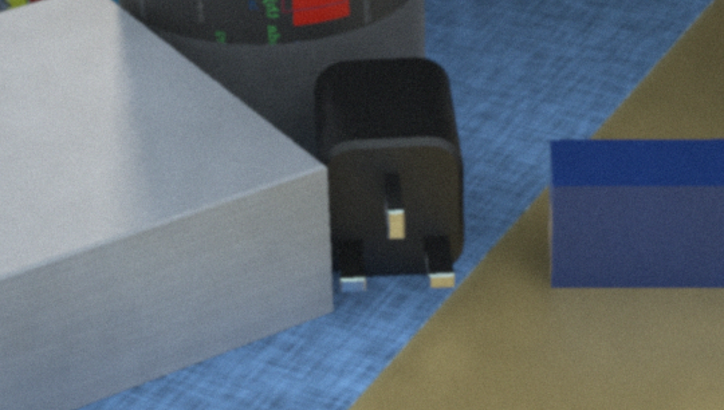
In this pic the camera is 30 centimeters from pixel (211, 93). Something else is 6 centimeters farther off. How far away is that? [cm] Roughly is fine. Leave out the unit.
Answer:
36
